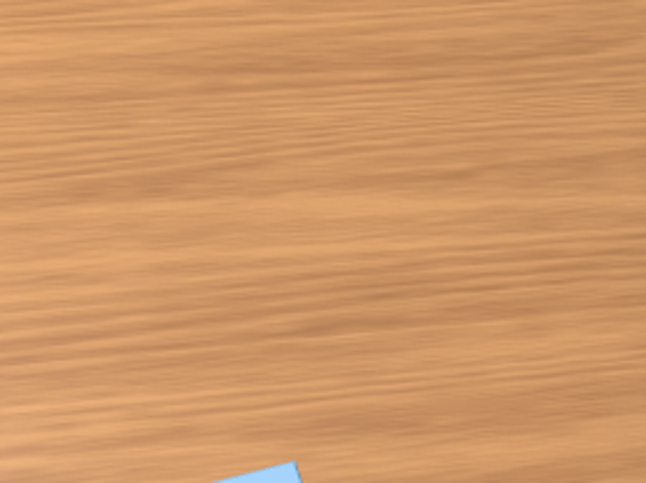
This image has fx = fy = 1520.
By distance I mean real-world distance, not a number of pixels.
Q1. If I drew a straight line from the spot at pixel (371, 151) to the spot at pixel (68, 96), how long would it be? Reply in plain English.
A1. The spot at pixel (371, 151) and the spot at pixel (68, 96) are 5.3 cm apart.

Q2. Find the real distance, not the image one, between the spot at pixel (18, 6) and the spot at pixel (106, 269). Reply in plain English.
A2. From the spot at pixel (18, 6) to the spot at pixel (106, 269) it is 6.1 cm.

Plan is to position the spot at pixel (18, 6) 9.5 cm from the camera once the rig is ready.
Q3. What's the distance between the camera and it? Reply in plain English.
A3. Measured from the camera, the spot at pixel (18, 6) is 27.6 cm away.

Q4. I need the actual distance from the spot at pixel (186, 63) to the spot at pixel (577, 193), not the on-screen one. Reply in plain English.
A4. The segment joining the spot at pixel (186, 63) and the spot at pixel (577, 193) has a length of 7.2 cm.

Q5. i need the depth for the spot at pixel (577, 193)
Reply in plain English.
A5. In camera coordinates, the spot at pixel (577, 193) has a depth of 25.5 cm.

